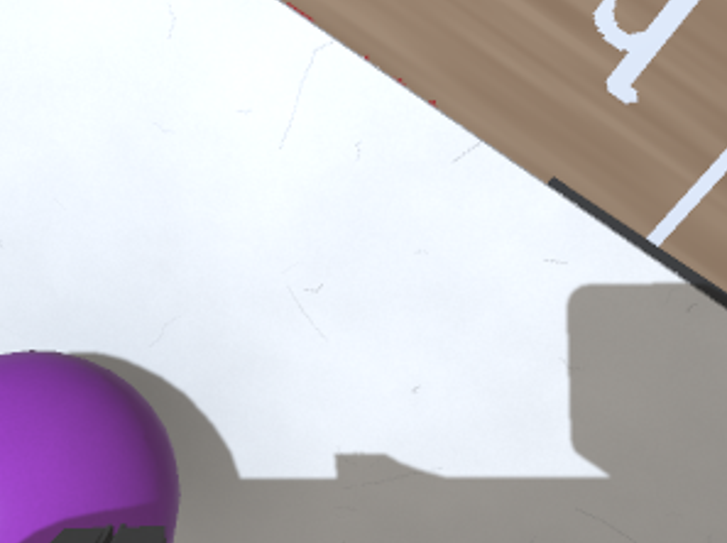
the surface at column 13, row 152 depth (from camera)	17 centimeters
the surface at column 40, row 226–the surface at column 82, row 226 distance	1 centimeter
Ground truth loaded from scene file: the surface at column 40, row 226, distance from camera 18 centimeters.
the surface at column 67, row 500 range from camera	14.6 centimeters
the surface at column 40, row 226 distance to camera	18 centimeters
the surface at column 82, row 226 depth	17.8 centimeters
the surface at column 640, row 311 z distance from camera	16.9 centimeters
